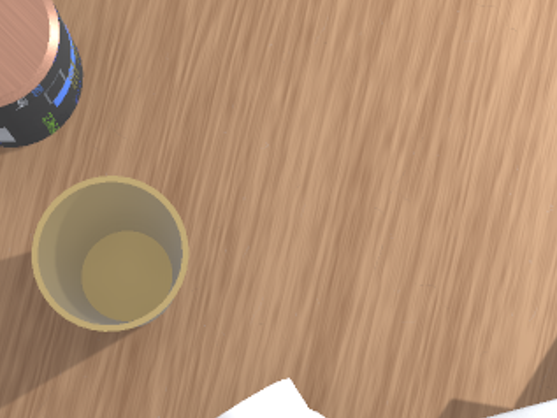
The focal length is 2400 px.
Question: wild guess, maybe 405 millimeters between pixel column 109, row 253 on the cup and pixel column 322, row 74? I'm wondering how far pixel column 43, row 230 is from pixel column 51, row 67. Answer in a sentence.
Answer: The 3D distance between pixel column 51, row 67 and pixel column 43, row 230 comes to 79 millimeters.

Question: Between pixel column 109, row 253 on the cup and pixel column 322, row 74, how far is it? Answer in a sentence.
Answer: As the crow flies, pixel column 109, row 253 on the cup to pixel column 322, row 74 is 145 millimeters.

